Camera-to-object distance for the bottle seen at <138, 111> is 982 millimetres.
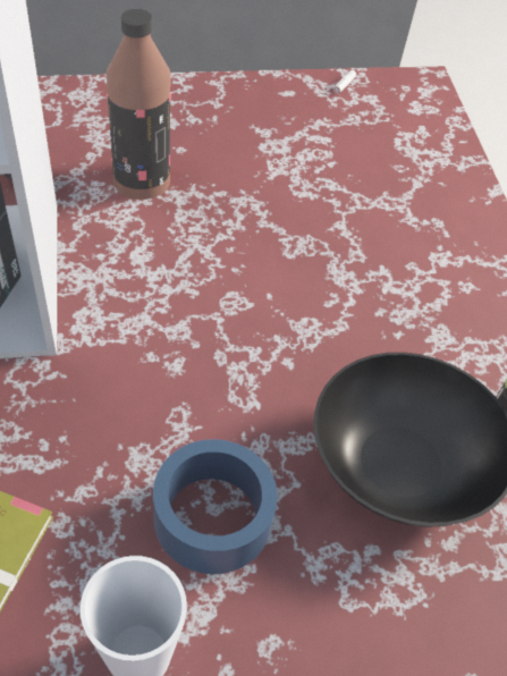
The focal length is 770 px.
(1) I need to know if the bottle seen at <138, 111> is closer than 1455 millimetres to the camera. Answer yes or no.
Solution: yes
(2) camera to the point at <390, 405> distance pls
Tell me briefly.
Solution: Along the camera's viewing axis, the point at <390, 405> is 889 millimetres out.
